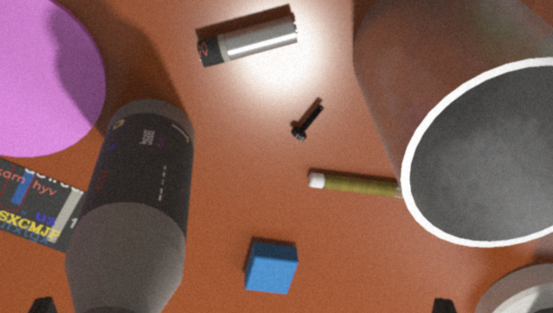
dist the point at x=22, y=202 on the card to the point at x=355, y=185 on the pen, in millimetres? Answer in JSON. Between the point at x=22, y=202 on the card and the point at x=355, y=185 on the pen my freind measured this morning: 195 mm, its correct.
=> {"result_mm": 195}
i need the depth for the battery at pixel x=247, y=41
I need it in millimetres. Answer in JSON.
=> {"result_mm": 272}
